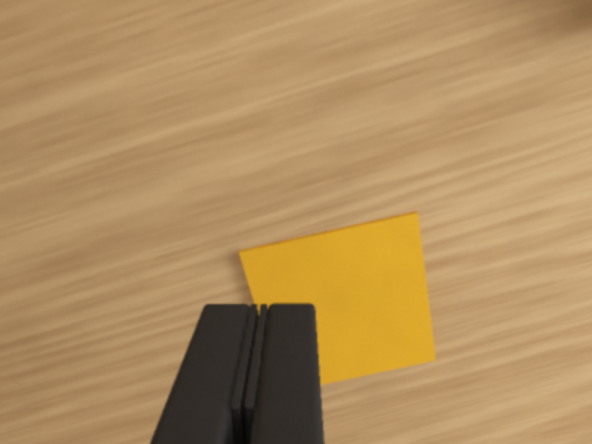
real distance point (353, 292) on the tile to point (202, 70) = 8.5 centimeters
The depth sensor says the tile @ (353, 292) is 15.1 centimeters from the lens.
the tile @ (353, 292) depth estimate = 15.1 centimeters
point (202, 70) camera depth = 13 centimeters
